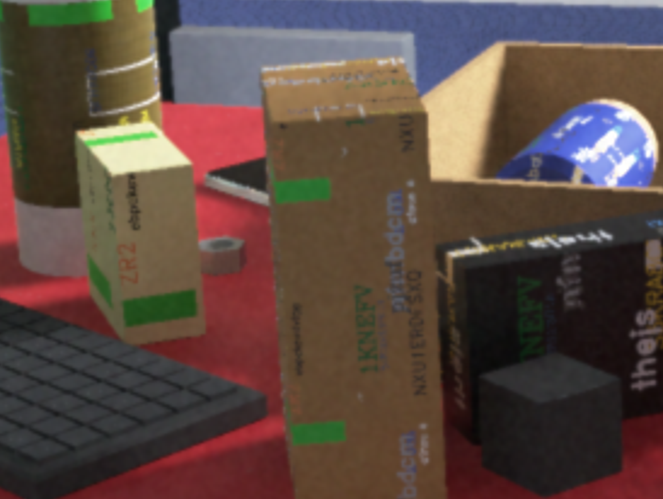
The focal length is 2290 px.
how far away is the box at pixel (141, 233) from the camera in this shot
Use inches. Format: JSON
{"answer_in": 45}
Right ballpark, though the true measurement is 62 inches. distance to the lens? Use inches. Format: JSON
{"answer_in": 62}
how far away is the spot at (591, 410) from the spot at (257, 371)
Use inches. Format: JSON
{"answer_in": 11.6}
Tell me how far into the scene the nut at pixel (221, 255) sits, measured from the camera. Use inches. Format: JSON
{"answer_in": 68.2}
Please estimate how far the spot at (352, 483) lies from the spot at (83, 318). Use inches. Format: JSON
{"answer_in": 16.5}
